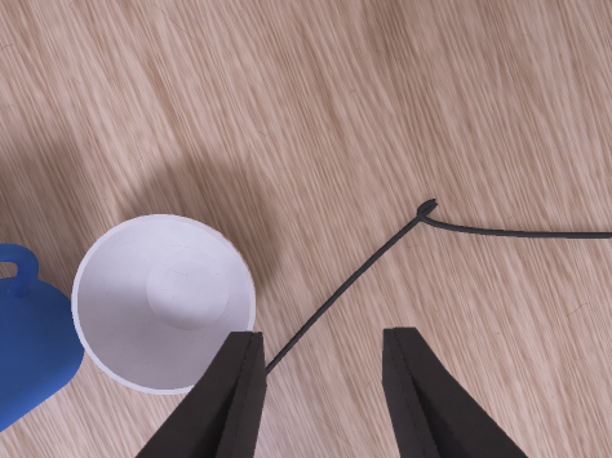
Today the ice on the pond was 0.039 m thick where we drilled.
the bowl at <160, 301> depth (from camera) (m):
0.243
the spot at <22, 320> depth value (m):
0.208
